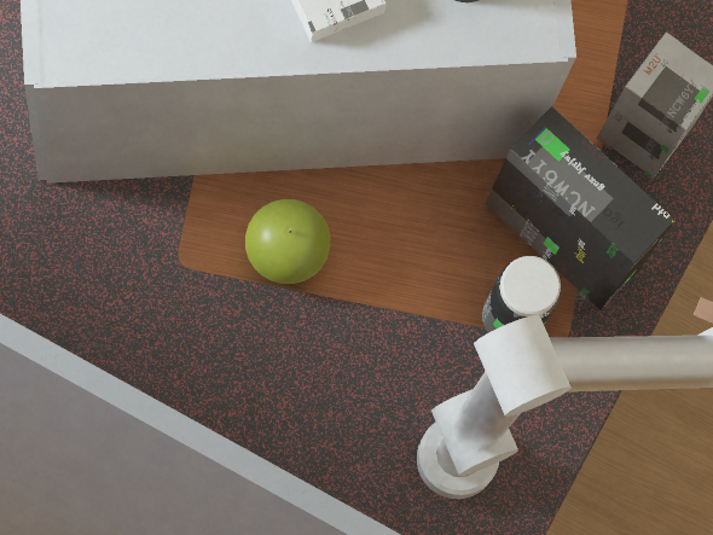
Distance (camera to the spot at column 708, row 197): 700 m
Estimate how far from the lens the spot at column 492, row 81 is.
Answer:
The camera is 2.6 m from the spot at column 492, row 81.
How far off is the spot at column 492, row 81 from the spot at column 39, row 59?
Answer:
About 0.42 m, straight-line.
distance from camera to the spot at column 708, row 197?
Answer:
Roughly 2.88 m. The 700 m figure must have the wrong number or unit.
